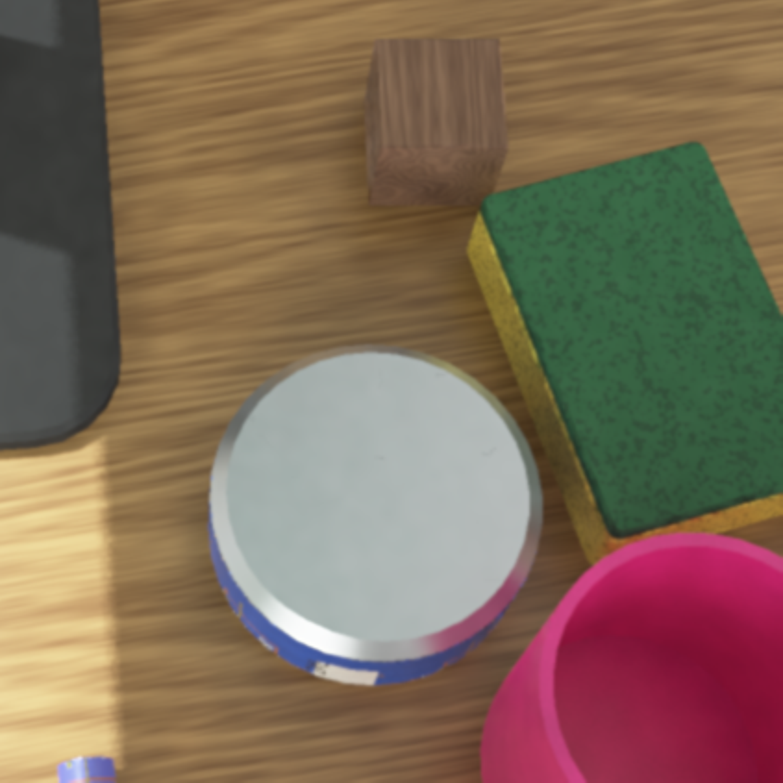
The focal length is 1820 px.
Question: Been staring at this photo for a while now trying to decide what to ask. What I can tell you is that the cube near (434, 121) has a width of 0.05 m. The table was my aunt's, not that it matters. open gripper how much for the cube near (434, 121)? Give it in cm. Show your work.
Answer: Physical size = 5.0 cm (as stated)
Answer: 5.0 cm
